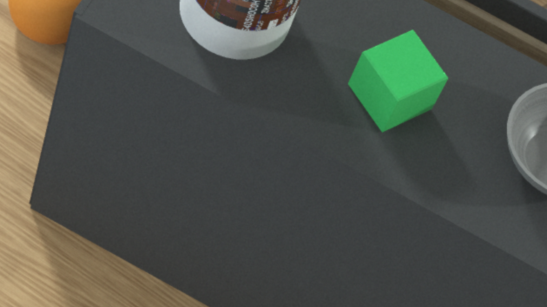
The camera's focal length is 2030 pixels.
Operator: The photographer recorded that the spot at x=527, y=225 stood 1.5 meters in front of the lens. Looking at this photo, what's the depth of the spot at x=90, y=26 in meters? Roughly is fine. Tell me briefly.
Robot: Along the camera's viewing axis, the spot at x=90, y=26 is 1.5 meters out.
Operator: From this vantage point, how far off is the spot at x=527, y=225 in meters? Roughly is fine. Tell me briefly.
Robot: Seen from the camera, the spot at x=527, y=225 lies at a depth of 1.5 meters.
